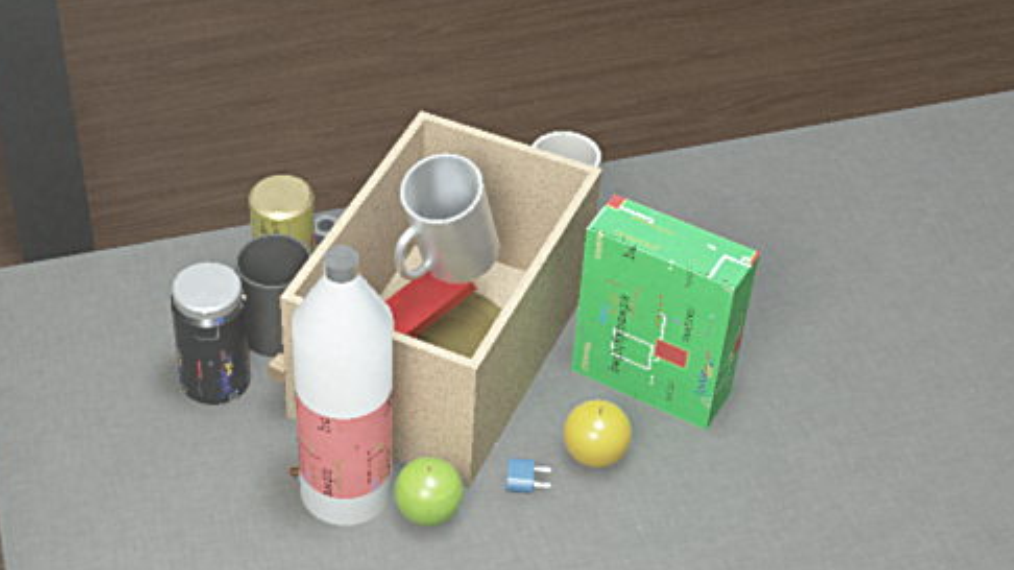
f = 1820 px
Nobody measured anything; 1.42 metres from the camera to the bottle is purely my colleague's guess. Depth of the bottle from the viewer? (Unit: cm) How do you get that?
Real span ~ 8.5 cm
Endpoints: (295, 386), (391, 386)
Span in the image = 391 - 295 = 96 px
Depth = focal length * real span / span in the image = 1820 * 8.5 / 96 = 161.1 cm
